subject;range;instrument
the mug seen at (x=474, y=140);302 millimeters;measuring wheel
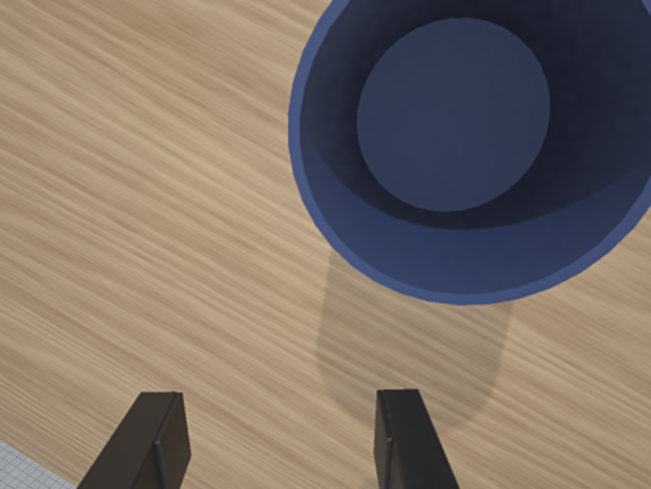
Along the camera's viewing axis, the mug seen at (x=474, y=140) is 302 millimeters out.
